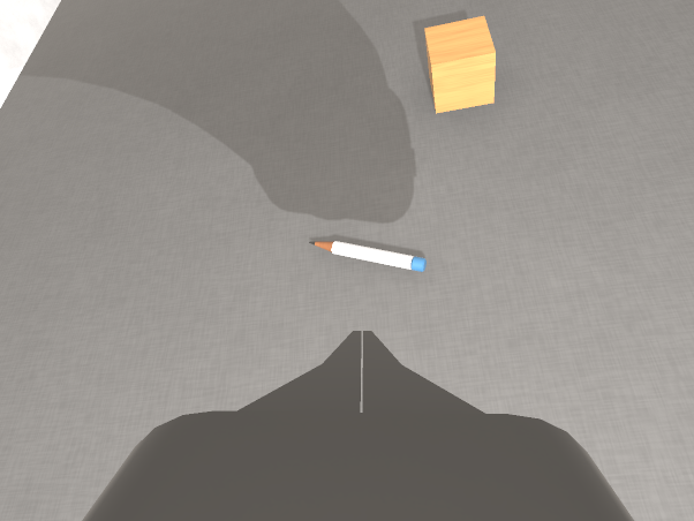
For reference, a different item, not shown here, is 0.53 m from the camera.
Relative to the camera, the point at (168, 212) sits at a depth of 0.391 m.
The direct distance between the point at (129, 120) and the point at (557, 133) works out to 0.397 m.
